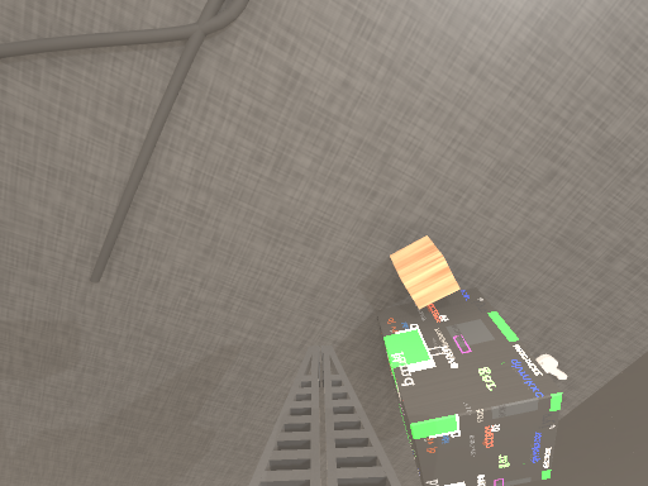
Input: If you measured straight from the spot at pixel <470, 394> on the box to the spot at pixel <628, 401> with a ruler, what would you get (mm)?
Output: about 1912 millimeters
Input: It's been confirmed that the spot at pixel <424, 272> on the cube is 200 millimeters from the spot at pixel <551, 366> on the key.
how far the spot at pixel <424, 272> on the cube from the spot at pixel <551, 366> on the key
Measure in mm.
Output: 200 millimeters
